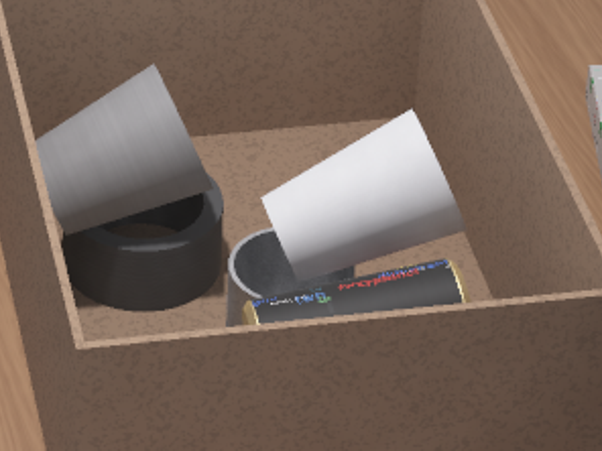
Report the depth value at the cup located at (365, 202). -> 1.67 meters
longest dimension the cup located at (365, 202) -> 0.1 meters
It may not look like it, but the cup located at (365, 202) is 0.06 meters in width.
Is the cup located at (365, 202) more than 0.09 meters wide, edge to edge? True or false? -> false
